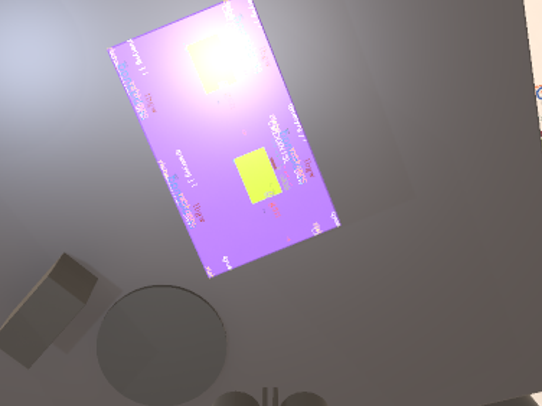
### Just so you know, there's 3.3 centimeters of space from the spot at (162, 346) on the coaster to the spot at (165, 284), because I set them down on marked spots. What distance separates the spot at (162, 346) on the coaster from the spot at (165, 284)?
3.3 centimeters.

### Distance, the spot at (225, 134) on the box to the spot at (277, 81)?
2.9 centimeters.

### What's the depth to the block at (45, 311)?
33.3 centimeters.

